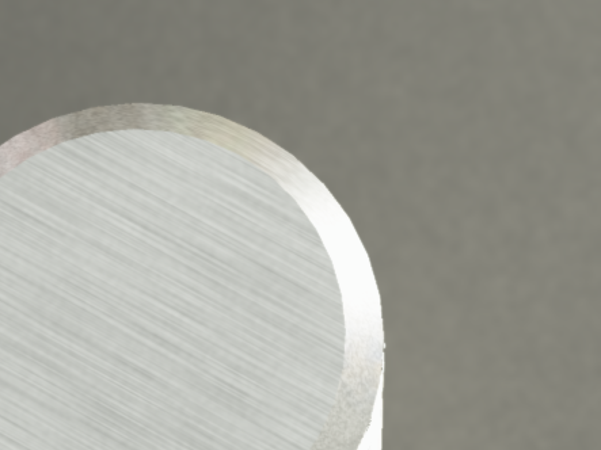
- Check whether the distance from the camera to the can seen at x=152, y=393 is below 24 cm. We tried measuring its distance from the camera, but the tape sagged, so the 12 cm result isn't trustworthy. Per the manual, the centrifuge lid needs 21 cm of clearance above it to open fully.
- Nope.
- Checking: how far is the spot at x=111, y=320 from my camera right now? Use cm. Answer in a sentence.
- The depth is 37 cm.
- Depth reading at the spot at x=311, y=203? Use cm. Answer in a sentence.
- I'd say 37 cm.
